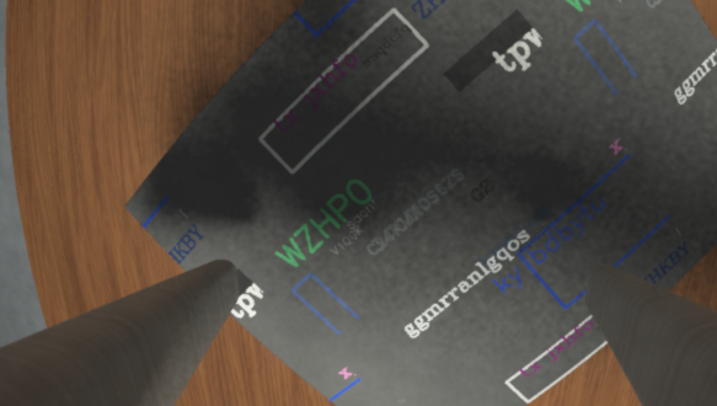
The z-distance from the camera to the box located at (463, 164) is 18.4 cm.
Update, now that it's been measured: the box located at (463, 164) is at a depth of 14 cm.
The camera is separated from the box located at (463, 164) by 14 cm.
